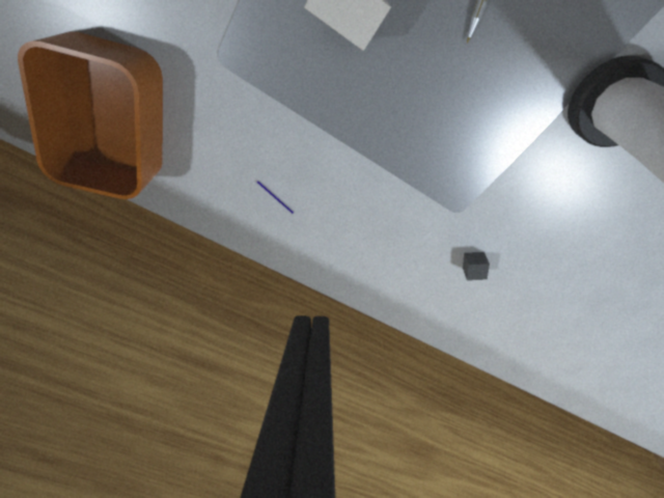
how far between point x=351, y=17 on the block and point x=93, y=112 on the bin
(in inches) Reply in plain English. 12.4 inches
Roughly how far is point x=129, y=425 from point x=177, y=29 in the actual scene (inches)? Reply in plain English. Somewhere around 16.3 inches.
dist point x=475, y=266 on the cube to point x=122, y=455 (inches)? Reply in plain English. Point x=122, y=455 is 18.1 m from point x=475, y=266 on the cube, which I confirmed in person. I think there's been a mix-up: it looks like 18.1 inches, not 18.1 m.
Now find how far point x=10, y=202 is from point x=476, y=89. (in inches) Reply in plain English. About 23.6 inches apart.
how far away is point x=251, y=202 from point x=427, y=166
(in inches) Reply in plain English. Roughly 9 inches in a straight line.
